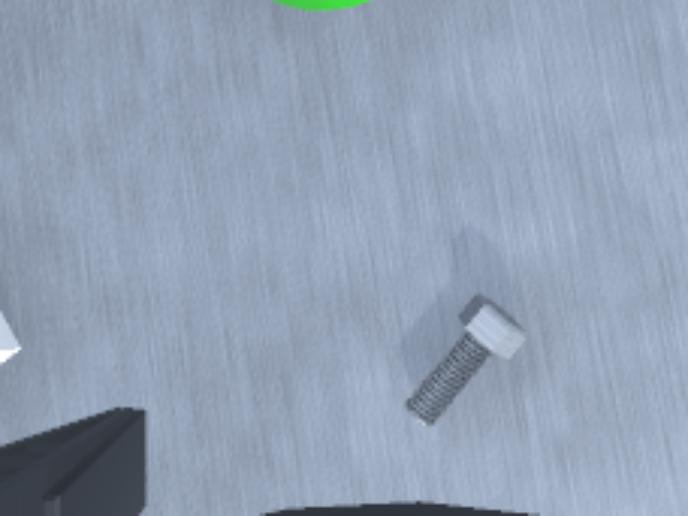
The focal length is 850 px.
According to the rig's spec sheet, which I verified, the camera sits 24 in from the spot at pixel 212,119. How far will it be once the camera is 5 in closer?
19 in
